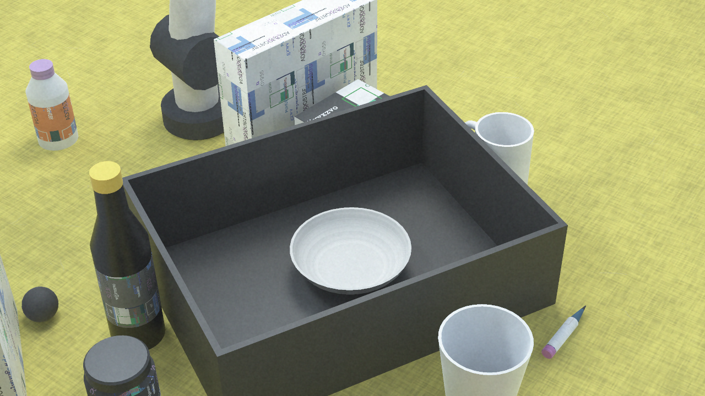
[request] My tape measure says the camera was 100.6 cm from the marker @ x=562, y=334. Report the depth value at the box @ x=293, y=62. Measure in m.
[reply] The camera is 1.175 m from the box @ x=293, y=62.
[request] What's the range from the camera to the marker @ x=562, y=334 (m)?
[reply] Based on your figure, 1.006 m.
